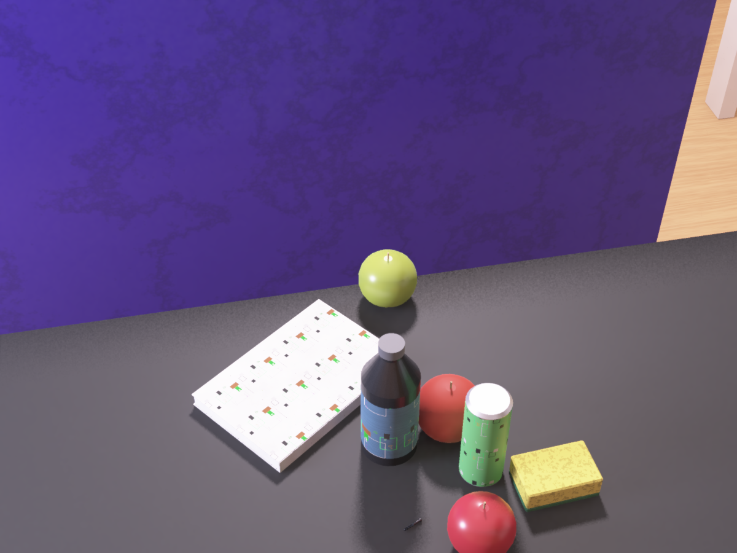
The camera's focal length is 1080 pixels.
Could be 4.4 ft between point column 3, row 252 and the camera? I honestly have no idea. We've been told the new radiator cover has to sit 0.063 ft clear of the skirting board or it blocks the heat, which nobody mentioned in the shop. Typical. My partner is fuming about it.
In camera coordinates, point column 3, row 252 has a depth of 5.7 ft.
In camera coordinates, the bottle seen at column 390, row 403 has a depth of 4 ft.
